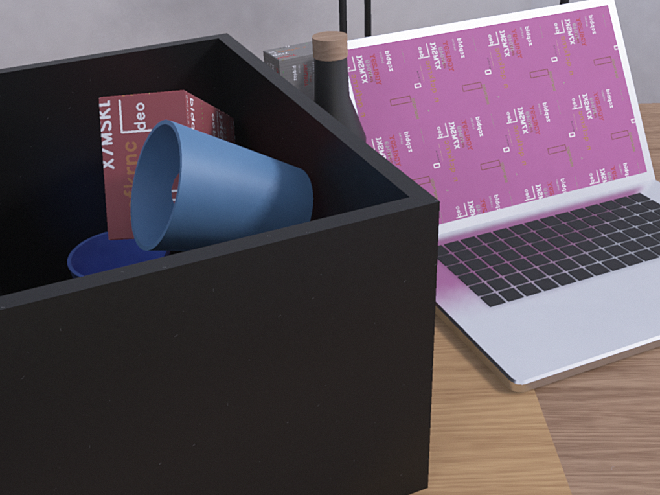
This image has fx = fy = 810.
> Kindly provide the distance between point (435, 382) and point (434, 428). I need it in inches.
2.1
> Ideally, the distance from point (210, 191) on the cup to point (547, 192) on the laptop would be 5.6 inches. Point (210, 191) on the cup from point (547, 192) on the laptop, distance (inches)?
18.8
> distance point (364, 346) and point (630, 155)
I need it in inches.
22.2
